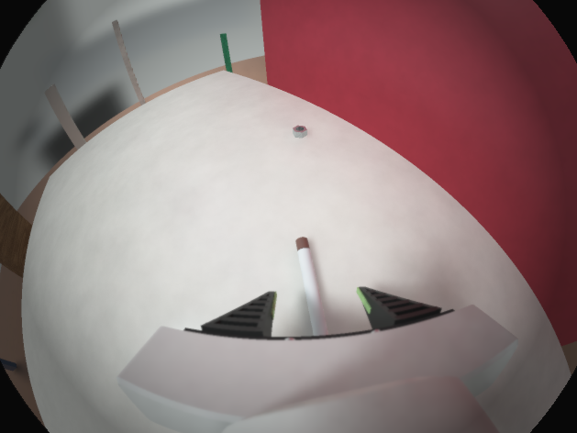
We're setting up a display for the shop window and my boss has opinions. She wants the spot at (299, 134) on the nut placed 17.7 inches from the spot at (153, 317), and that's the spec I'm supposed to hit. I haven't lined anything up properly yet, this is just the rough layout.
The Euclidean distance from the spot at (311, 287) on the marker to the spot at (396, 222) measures 4.6 inches.
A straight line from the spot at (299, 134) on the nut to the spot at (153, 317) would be 11.4 inches long.
